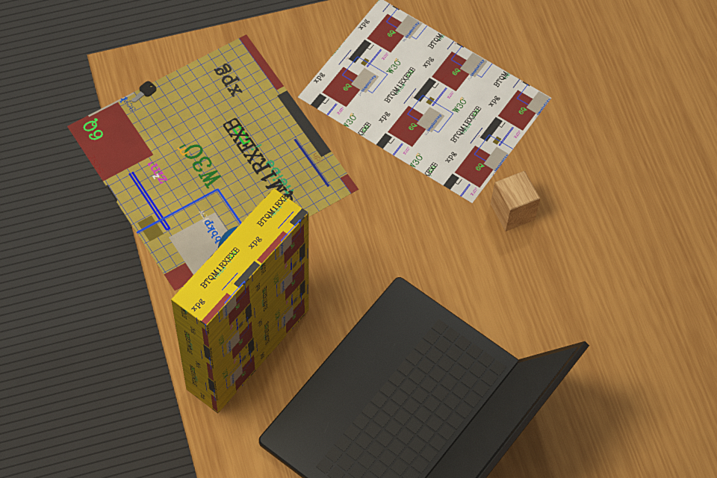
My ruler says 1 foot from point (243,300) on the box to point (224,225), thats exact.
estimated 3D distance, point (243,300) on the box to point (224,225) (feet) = 1
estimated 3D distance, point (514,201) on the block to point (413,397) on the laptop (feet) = 1
